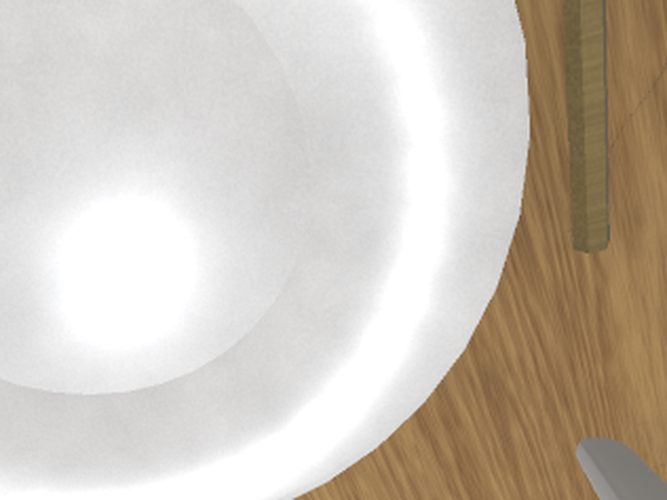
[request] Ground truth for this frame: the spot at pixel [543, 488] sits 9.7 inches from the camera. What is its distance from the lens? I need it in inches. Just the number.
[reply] 9.7
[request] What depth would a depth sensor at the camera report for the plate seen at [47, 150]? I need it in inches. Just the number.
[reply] 6.8
